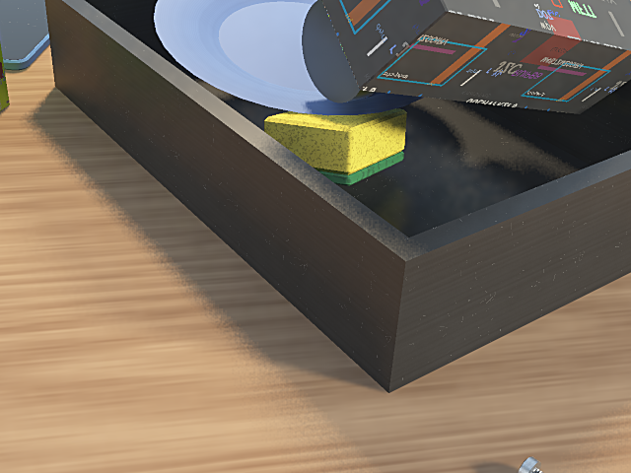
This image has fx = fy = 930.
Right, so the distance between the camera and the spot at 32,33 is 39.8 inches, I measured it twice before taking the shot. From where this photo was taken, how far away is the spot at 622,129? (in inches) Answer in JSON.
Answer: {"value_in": 31.6}
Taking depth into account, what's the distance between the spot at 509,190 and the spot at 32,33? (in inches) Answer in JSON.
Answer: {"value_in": 21.8}
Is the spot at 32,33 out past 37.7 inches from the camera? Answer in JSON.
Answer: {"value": true}
